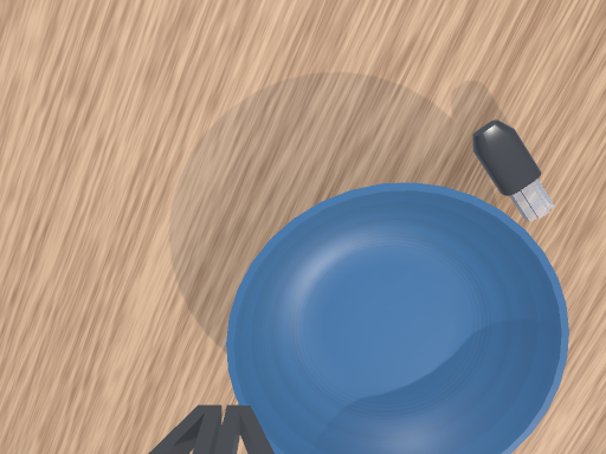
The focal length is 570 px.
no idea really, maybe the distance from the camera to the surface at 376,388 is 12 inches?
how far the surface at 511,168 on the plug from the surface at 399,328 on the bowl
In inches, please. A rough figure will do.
approximately 3 inches

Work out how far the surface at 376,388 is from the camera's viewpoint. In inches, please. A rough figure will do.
approximately 10 inches

